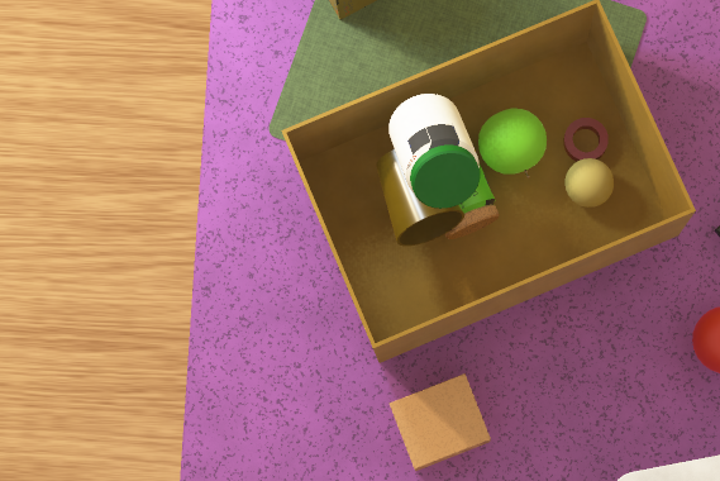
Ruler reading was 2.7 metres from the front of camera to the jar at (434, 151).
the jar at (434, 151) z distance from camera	2.7 metres.
